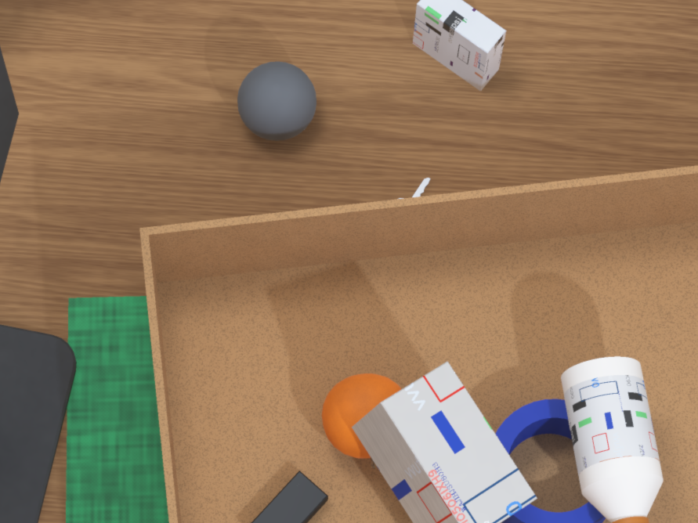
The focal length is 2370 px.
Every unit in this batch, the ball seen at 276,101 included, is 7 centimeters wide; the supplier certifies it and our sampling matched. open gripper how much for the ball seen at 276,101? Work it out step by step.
Real size ≈ 7.0 cm (as stated)
There's nothing to calculate: the width is 7.0 cm.
